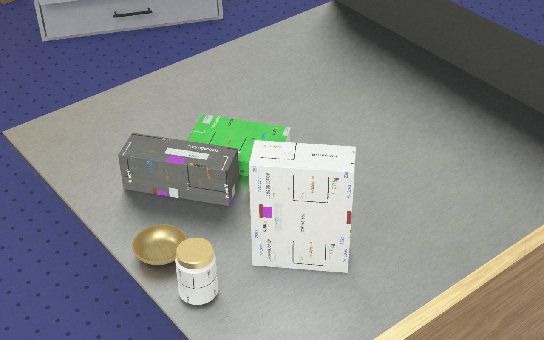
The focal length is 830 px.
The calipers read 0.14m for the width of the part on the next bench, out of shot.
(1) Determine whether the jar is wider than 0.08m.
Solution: no
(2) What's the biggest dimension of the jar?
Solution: 0.11m or so.
